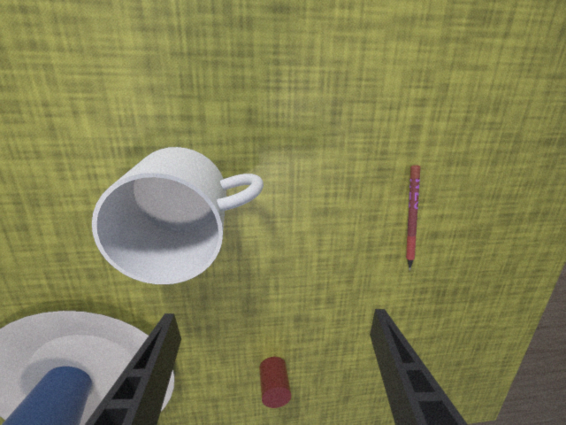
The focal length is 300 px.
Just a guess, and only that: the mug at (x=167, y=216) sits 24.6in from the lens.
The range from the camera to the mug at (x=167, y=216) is 11.9in.
